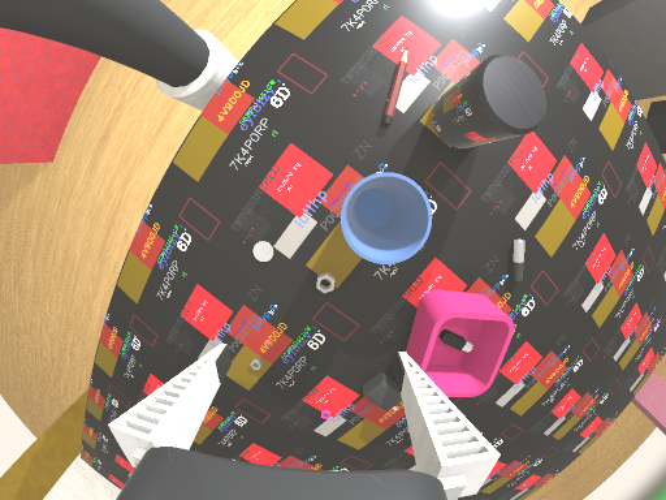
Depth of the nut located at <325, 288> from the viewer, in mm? The distance from the camera to the nut located at <325, 288> is 324 mm.
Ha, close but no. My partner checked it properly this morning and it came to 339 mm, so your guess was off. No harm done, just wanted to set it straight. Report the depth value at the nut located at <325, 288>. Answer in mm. The nut located at <325, 288> sits 339 mm from the camera.
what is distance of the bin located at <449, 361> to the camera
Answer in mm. In camera coordinates, the bin located at <449, 361> has a depth of 362 mm.
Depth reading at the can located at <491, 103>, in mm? The z-distance from the camera to the can located at <491, 103> is 175 mm.
